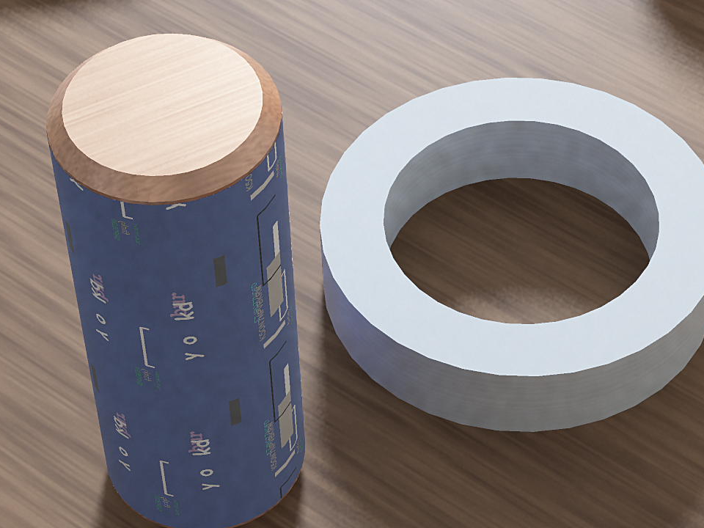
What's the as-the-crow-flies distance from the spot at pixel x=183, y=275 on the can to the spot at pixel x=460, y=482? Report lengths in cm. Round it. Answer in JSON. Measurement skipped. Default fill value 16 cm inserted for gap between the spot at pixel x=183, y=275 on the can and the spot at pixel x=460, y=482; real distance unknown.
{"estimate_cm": 12}
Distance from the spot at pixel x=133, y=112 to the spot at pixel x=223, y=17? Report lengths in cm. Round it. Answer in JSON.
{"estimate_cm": 22}
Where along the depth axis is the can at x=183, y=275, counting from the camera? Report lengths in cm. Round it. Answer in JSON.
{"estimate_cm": 52}
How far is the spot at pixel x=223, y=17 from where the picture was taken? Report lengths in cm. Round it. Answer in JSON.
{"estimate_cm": 73}
